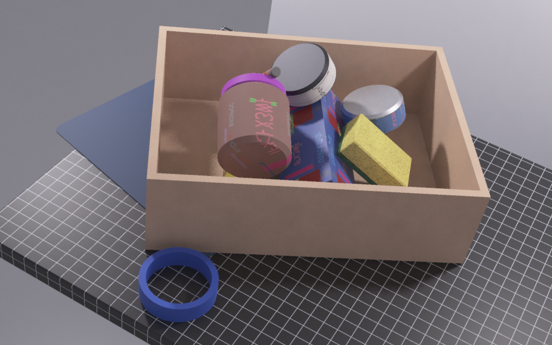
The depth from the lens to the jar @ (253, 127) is 100.5 cm.
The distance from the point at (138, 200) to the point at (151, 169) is 13.9 cm.
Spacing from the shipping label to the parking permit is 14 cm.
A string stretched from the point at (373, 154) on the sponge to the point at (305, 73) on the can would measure 14 cm.
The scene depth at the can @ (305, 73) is 111.3 cm.
